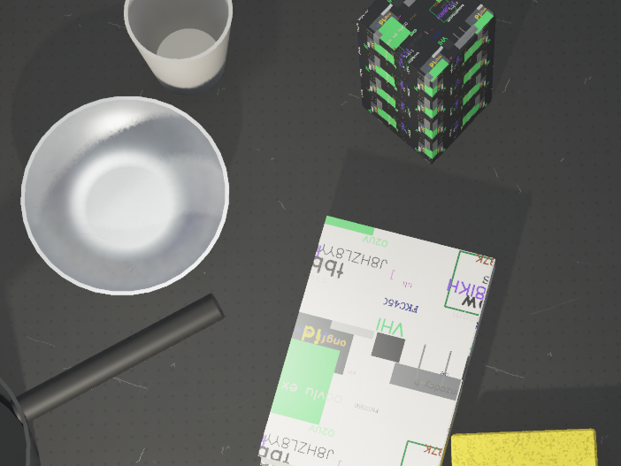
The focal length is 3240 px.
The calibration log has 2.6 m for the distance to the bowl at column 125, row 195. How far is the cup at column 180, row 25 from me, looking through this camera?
Approximately 2.63 m
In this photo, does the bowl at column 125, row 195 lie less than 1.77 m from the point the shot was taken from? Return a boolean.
False
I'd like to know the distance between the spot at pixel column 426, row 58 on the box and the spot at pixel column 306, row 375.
Approximately 0.28 m
